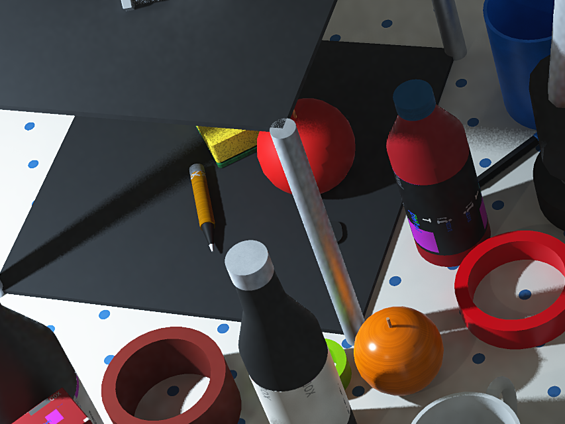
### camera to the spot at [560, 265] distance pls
1.6 meters

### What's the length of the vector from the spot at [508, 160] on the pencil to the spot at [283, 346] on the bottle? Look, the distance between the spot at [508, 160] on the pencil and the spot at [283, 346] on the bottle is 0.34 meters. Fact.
0.34 meters

